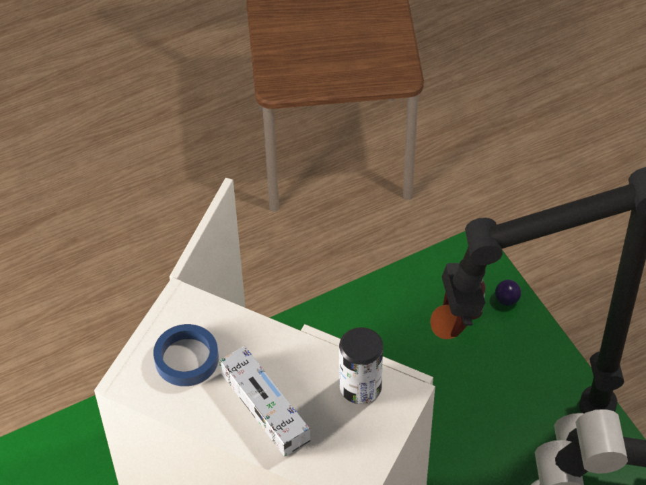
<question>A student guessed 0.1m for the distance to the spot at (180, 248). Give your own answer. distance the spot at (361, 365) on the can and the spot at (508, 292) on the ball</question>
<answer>Around 1.07m.</answer>
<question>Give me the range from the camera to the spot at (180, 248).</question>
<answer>About 4.15m.</answer>
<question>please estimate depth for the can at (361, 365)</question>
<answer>2.23m from the camera.</answer>
